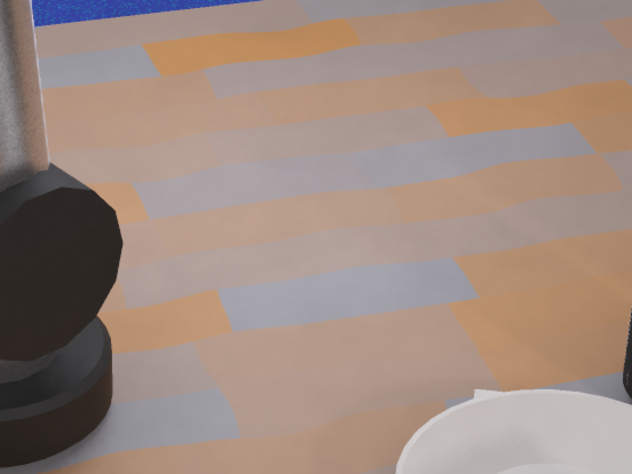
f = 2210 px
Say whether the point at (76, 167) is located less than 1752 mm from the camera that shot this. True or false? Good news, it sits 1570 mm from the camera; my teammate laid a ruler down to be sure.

true

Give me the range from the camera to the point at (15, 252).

The depth is 1211 mm.

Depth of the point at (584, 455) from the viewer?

It's 1291 mm away.

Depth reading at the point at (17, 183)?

1215 mm from the camera.

